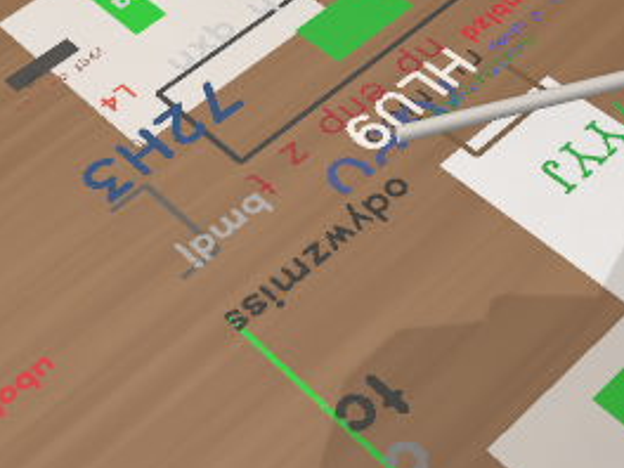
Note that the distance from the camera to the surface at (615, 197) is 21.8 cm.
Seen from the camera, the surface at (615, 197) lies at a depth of 21.8 cm.
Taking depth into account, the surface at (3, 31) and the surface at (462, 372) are 15.1 cm apart.
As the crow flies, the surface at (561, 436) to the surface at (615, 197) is 5.8 cm.
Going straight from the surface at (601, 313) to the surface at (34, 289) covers 11.9 cm.
